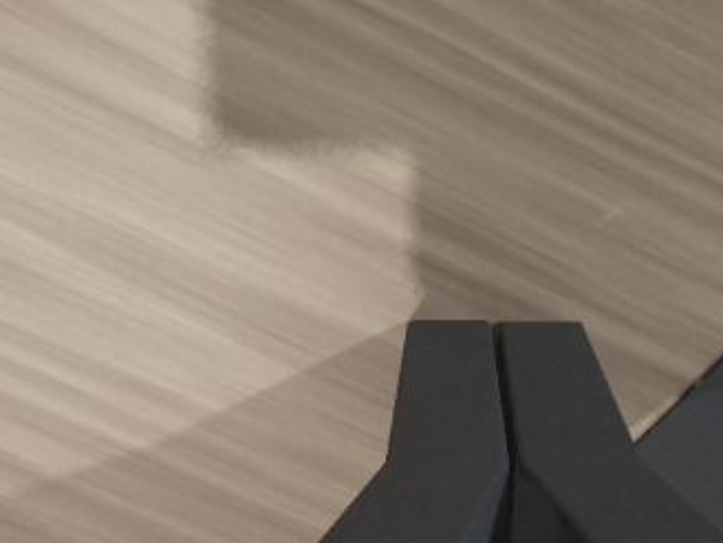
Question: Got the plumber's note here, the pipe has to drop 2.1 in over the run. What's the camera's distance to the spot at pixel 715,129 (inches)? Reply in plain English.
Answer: Close to 4.7 in.

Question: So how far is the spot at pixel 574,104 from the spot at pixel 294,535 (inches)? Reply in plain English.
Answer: It comes to 2.4 in.

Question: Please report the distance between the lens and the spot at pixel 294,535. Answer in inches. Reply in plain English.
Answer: Roughly 5.7 in from the viewpoint.

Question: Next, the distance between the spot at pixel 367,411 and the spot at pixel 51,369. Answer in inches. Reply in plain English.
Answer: Roughly 1.4 in in a straight line.

